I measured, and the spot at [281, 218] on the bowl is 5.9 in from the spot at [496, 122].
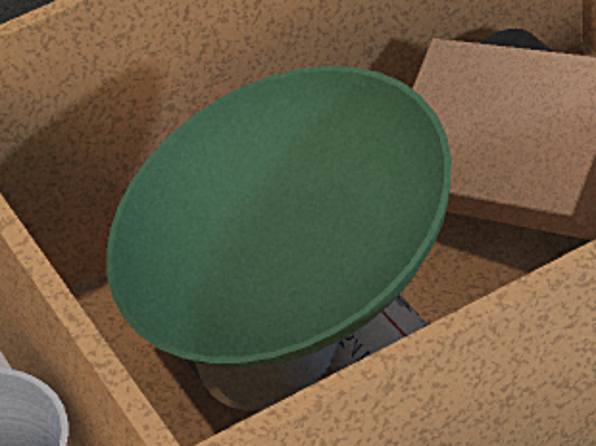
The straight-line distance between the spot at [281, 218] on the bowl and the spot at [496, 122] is 5.9 in.
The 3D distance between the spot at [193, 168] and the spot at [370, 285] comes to 4.2 in.
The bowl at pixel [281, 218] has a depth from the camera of 28.8 in.
